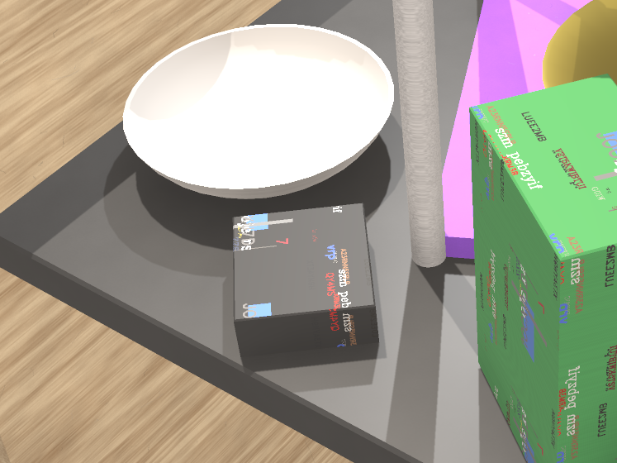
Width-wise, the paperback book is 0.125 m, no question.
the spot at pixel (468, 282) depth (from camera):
0.743 m
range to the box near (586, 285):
0.533 m
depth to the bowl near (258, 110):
0.867 m
